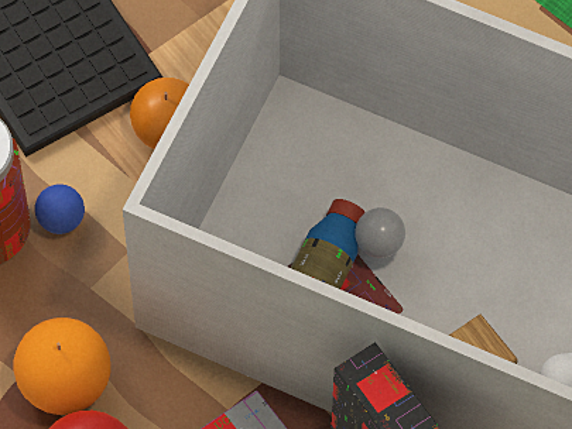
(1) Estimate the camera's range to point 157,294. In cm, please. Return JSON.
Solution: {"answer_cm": 227}
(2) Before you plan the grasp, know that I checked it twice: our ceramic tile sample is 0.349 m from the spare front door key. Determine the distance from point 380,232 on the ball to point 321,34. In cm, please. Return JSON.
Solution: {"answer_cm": 16}
